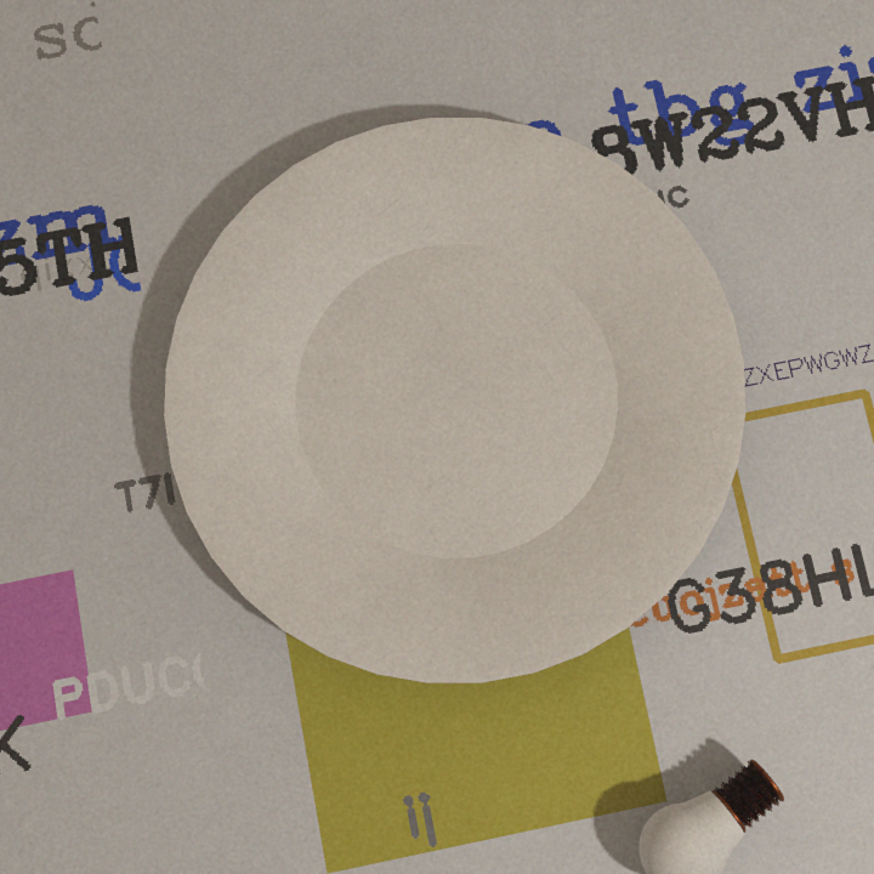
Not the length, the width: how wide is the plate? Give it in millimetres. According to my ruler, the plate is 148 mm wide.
148

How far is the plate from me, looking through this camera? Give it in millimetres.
387

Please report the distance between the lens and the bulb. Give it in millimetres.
351

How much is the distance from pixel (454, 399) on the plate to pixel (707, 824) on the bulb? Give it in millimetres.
125

